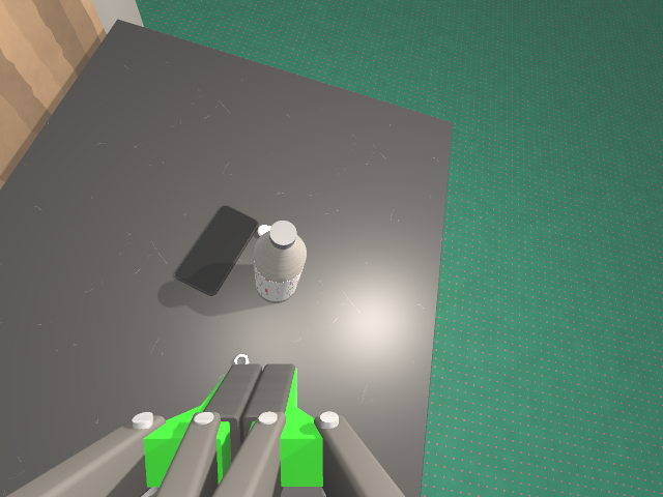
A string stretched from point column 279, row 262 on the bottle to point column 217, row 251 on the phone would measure 202 mm.
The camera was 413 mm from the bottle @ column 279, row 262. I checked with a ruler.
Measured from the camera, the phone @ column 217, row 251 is 570 mm away.
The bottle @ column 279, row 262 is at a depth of 413 mm.
